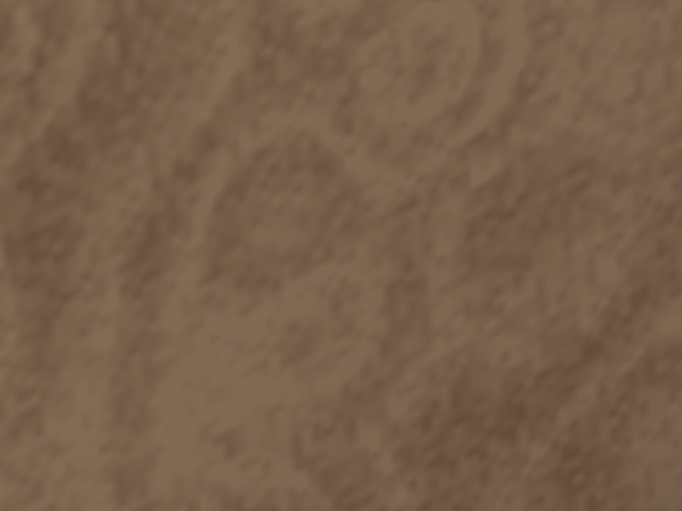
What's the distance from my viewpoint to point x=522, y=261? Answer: Looks like 0.788 meters.
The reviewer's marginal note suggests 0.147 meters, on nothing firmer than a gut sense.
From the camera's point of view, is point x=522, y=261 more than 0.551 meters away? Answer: yes
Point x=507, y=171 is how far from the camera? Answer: Estimated at 0.777 meters.
